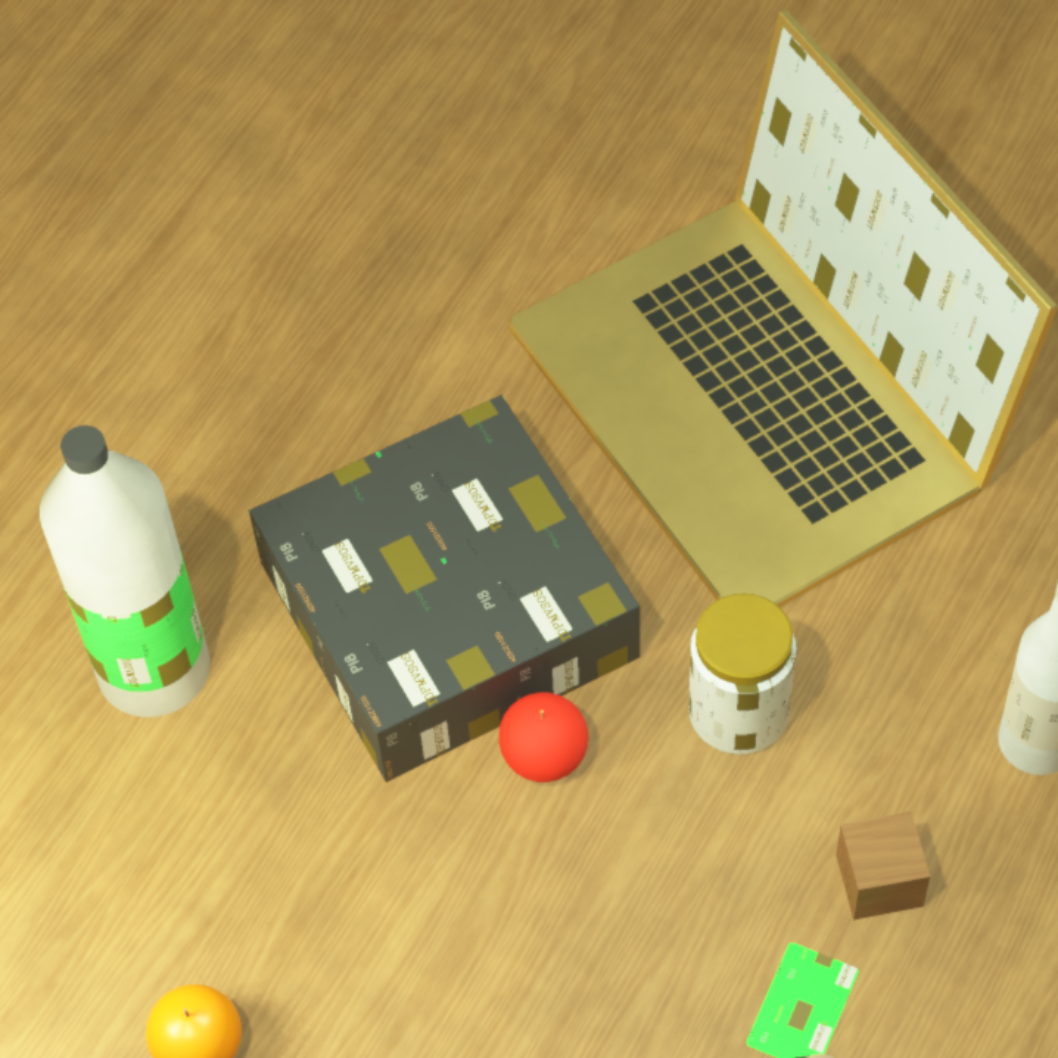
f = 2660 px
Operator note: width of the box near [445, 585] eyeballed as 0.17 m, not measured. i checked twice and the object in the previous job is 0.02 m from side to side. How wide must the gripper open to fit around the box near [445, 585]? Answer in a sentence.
The box near [445, 585] has a width of 0.23 m.
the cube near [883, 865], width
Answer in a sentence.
Measured across, the cube near [883, 865] comes to 0.06 m.
